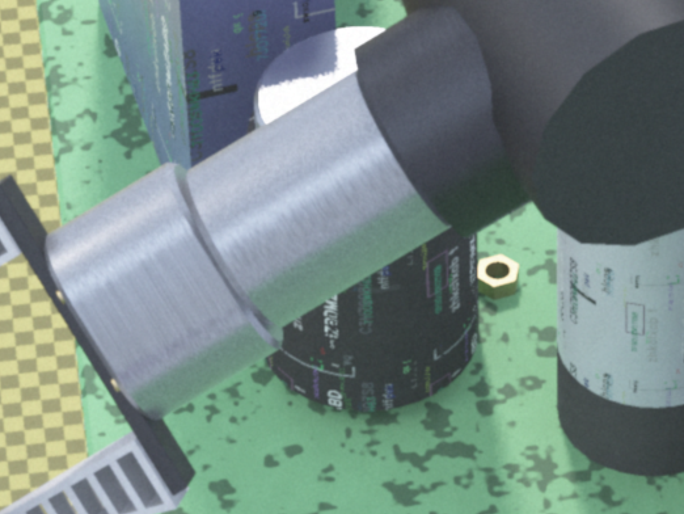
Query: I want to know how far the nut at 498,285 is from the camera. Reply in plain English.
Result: Somewhere near 2.06 meters.
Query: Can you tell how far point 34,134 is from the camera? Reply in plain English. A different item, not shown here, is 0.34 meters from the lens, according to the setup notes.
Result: Roughly 3.18 meters from the viewpoint.
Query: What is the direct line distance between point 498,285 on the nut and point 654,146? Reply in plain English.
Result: I'd say 0.46 meters.
